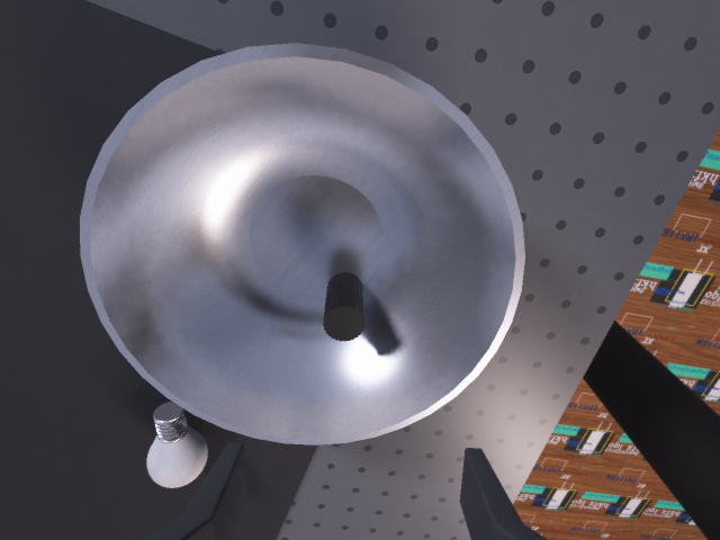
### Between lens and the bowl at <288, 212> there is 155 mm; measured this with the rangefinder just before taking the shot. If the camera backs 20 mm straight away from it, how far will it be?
175 mm

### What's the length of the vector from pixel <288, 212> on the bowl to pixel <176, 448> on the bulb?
About 123 mm

